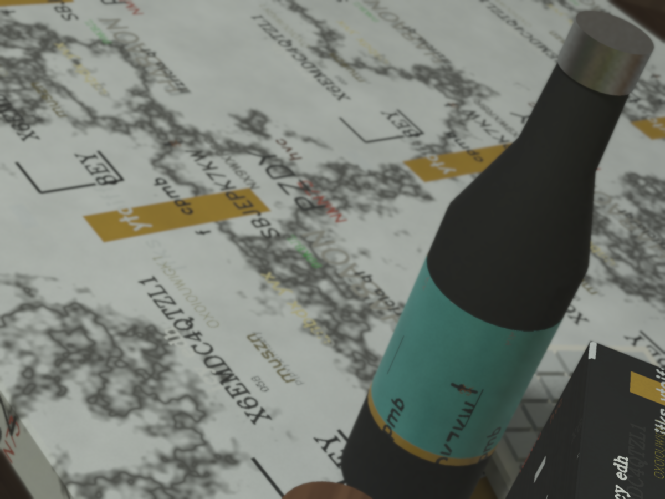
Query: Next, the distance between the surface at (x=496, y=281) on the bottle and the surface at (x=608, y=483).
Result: ~15.5 centimeters
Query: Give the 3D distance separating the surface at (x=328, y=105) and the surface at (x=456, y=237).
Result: ~35.8 centimeters
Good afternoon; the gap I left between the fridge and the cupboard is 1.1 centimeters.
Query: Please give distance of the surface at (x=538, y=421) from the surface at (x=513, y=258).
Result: ~16 centimeters
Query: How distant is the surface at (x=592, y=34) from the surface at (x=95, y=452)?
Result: ~26.4 centimeters
